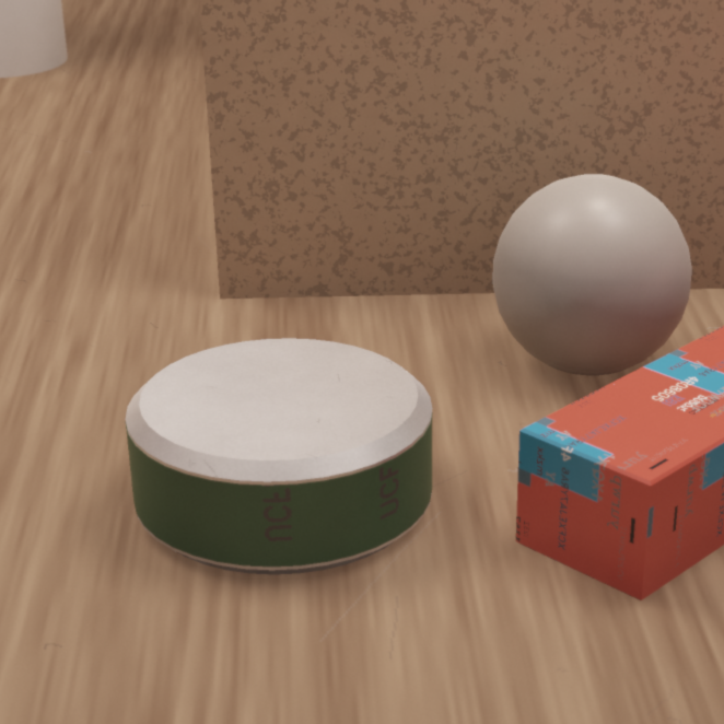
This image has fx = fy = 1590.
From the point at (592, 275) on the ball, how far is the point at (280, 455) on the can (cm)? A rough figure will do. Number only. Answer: 13
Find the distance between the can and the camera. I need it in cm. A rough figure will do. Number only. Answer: 41
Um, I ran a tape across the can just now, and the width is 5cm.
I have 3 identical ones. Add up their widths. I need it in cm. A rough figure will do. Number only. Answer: 15
